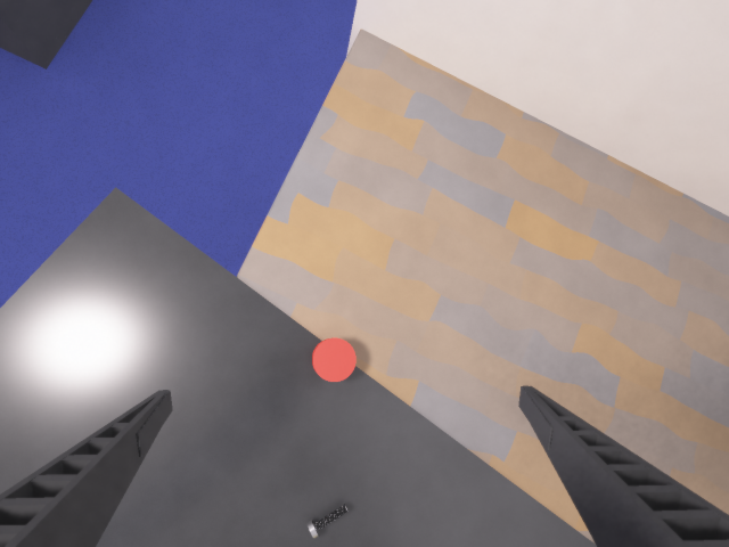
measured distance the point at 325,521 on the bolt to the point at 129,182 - 48in
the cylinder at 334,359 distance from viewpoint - 16in
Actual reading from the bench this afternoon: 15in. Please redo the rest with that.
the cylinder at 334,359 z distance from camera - 15in
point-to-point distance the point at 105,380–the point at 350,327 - 8in
